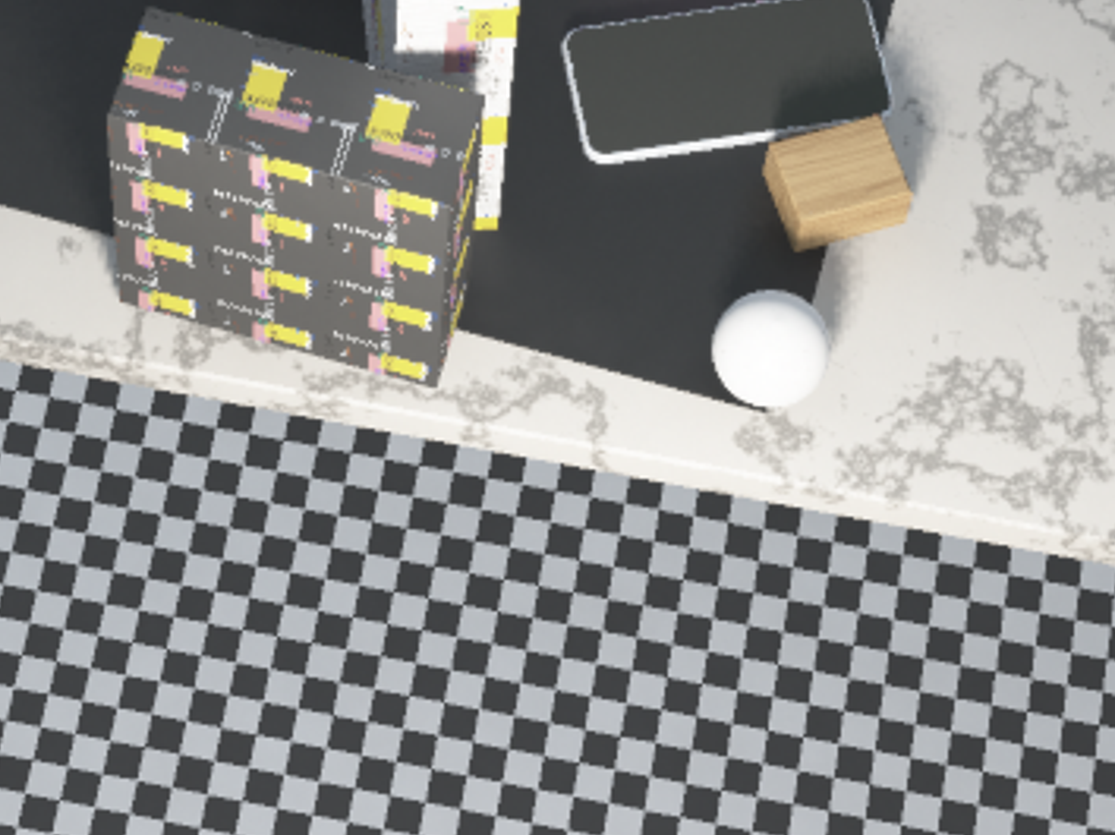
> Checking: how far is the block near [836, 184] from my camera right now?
approx. 7.2ft
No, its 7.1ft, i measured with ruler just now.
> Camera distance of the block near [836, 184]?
7.1ft
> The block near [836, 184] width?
approx. 0.2ft
